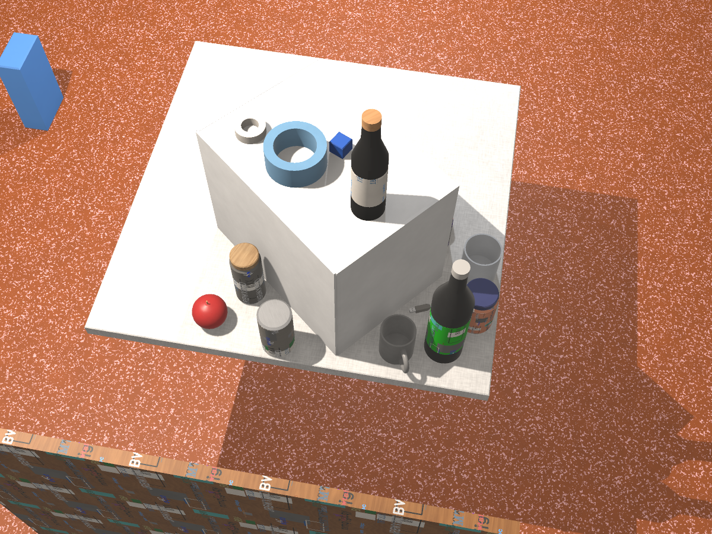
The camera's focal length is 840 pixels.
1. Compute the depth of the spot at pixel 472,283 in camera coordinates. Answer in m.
1.6
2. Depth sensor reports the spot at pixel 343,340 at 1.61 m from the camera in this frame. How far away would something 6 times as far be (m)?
9.66
